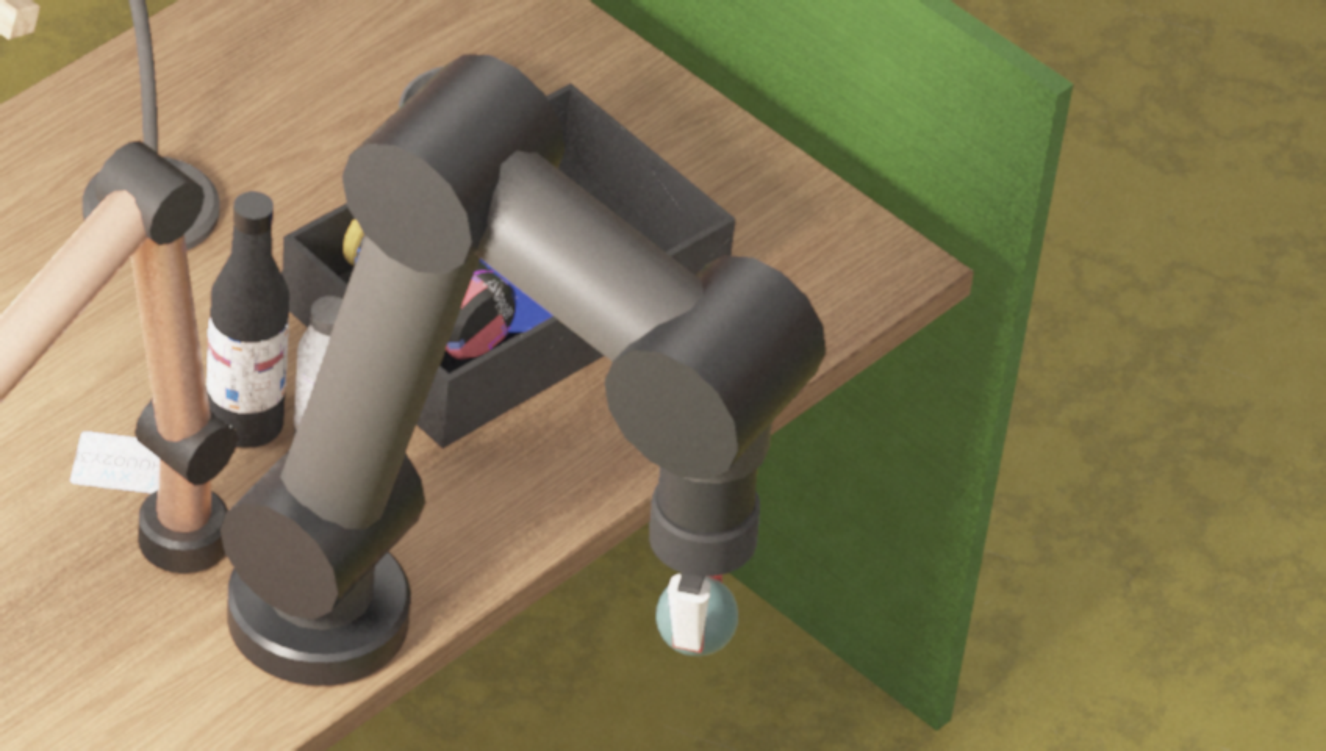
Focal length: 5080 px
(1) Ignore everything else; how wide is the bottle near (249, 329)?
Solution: 0.06 metres
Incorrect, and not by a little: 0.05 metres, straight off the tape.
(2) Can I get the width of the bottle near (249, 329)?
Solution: 0.05 metres
